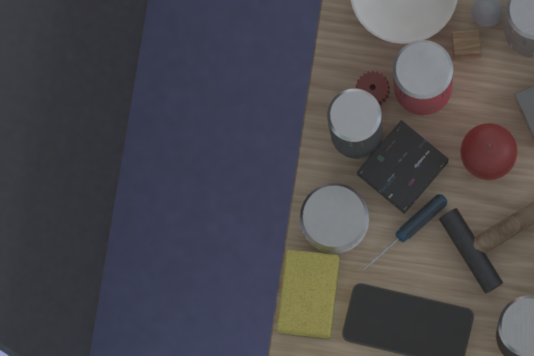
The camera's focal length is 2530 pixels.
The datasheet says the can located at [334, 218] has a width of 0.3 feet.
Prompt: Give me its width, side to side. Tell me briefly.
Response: 0.3 feet

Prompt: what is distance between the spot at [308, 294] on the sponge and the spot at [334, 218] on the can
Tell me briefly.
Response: I get 0.4 feet.

